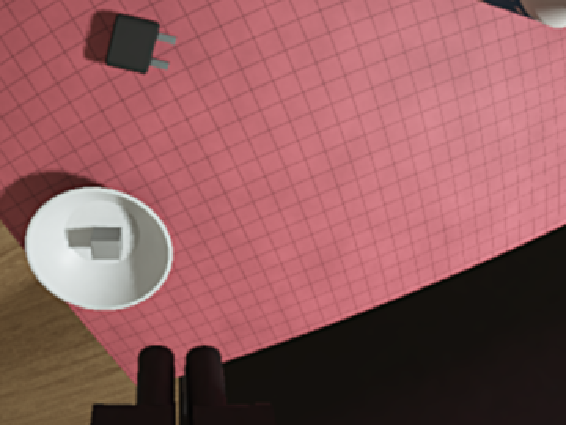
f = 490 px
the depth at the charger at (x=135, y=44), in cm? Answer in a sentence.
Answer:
I'd estimate 35 cm.
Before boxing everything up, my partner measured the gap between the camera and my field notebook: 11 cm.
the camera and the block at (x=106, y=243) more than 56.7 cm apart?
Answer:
no
